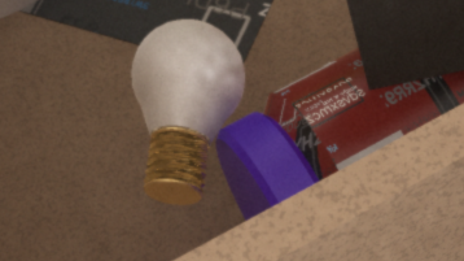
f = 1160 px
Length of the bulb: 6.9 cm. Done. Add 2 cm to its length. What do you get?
8.9 cm
